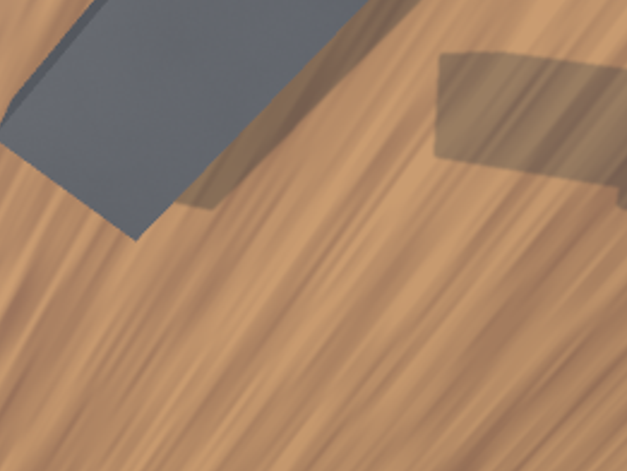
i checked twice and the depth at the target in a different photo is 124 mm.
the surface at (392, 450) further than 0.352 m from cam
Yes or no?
No

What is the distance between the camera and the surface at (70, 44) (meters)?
0.191 m

